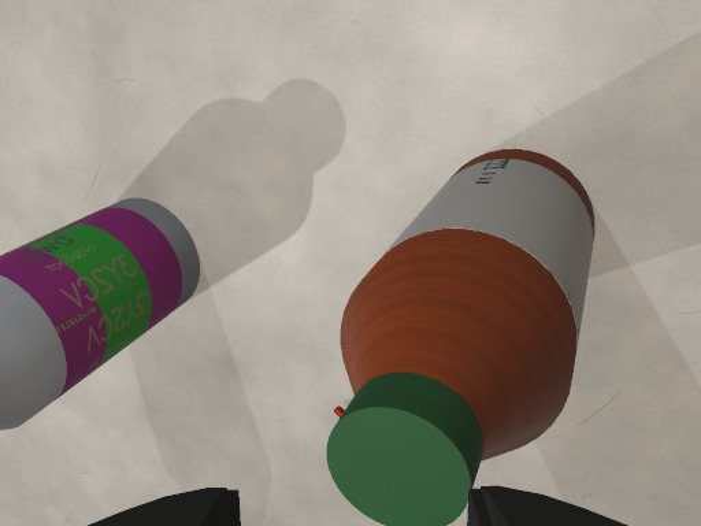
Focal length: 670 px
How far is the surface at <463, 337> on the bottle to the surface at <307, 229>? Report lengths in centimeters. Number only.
16
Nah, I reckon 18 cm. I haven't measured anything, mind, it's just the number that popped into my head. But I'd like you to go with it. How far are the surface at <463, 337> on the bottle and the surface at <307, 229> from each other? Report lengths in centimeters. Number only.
16
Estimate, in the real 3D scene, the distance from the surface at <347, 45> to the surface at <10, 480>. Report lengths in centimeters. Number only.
38
